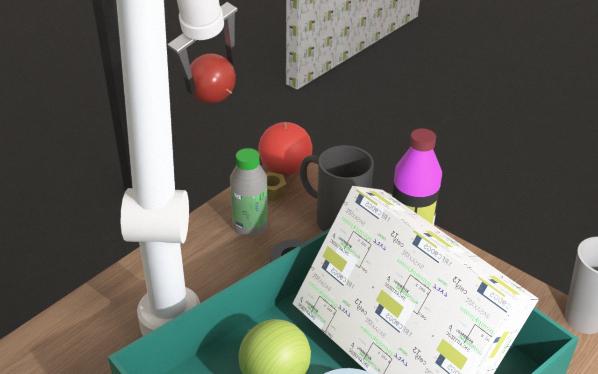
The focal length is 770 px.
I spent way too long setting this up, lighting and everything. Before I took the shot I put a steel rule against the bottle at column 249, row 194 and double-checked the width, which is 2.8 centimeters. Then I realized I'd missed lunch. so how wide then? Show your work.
True size = 2.8 cm (your figure)
So the width is 2.8 cm.
